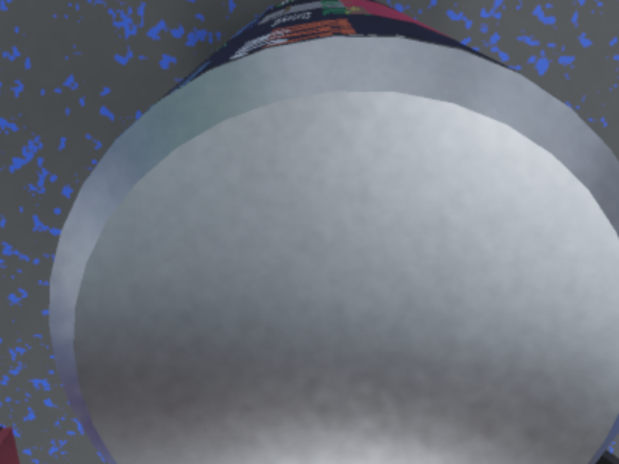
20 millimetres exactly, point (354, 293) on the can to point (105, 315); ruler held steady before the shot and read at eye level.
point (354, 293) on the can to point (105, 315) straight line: 20 millimetres.
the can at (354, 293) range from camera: 51 millimetres.
